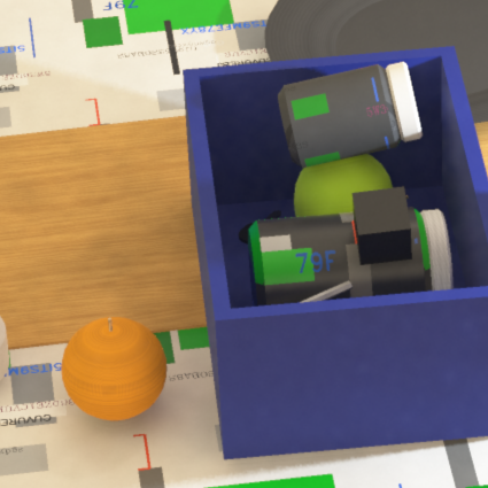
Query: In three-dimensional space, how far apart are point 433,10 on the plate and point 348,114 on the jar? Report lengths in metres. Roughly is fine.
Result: 0.4 meters.
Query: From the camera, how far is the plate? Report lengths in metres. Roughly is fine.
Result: 2.6 meters.
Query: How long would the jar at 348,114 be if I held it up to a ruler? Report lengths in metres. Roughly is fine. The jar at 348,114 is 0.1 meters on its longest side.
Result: 0.1 meters.
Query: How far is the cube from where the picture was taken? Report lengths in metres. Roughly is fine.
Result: 2.3 meters.
